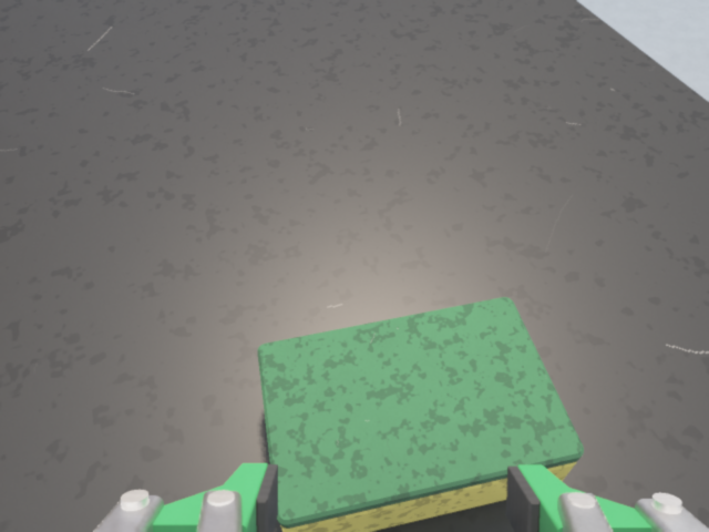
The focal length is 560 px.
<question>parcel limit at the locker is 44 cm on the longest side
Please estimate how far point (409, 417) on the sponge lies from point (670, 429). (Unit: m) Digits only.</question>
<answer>0.101</answer>
